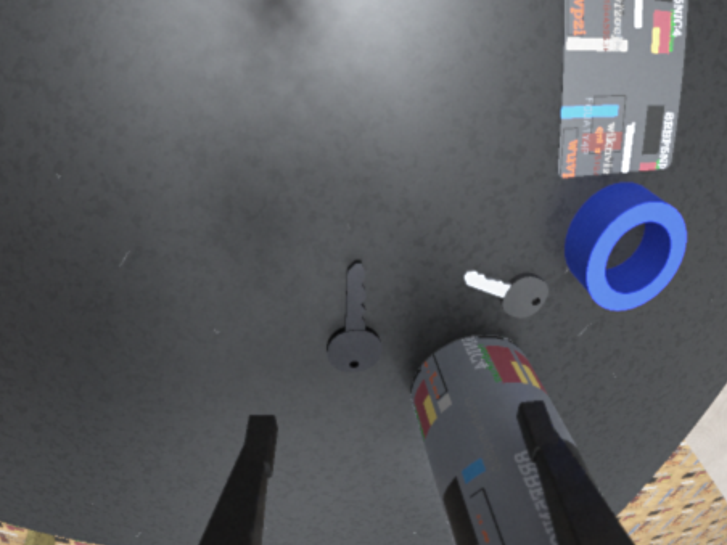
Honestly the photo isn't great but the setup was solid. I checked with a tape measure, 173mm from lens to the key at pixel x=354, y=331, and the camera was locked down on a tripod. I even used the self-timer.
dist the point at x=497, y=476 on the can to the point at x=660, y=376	142mm.
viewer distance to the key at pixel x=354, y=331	173mm.
